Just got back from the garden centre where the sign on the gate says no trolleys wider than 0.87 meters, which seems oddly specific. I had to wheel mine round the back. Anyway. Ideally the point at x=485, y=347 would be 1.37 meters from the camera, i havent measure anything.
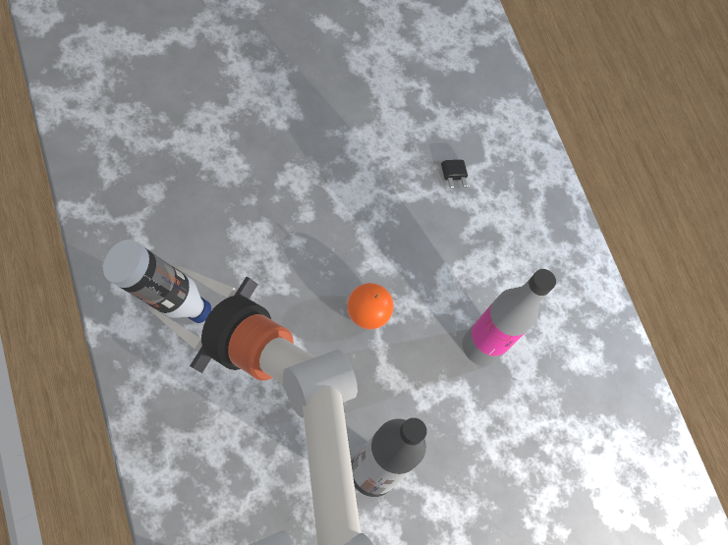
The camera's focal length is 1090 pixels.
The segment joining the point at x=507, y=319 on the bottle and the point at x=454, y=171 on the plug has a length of 0.33 meters.
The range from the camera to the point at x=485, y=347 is 1.52 meters.
